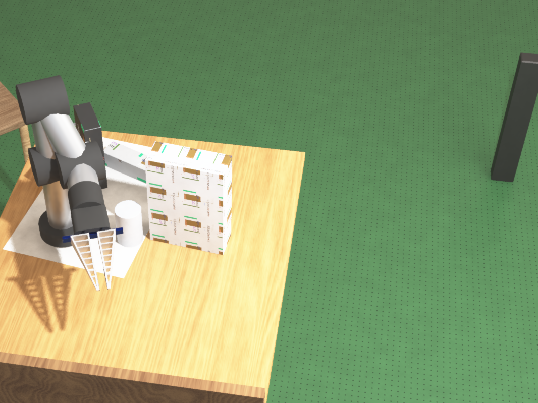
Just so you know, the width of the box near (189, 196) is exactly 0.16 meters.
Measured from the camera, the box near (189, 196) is 1.81 meters away.
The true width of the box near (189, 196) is 0.16 meters.
